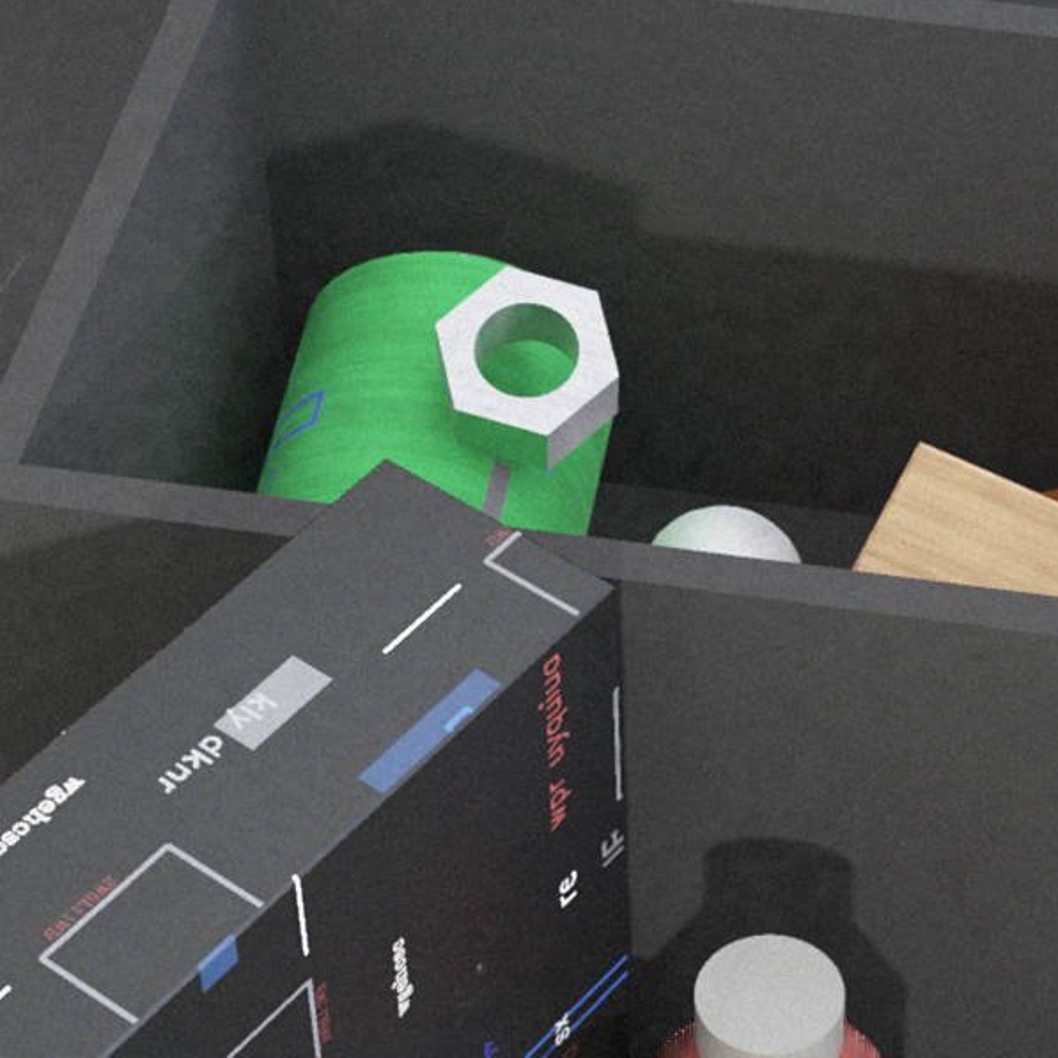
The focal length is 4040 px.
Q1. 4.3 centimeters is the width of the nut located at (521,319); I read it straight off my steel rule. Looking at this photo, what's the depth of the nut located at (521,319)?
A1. 104.9 centimeters

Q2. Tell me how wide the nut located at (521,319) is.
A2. 4.3 centimeters

